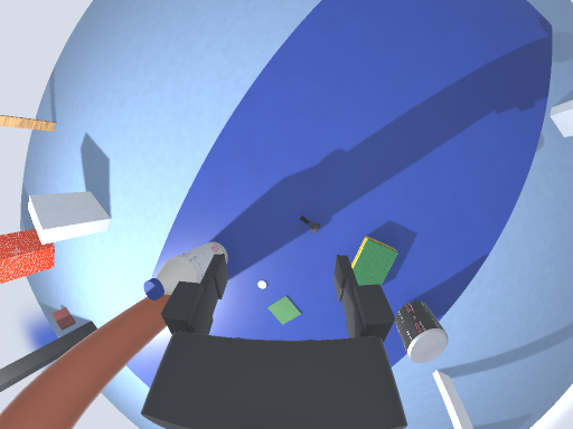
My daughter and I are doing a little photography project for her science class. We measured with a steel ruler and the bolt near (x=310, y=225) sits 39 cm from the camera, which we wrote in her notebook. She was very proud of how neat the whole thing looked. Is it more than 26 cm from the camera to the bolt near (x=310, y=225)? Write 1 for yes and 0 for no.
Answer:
1
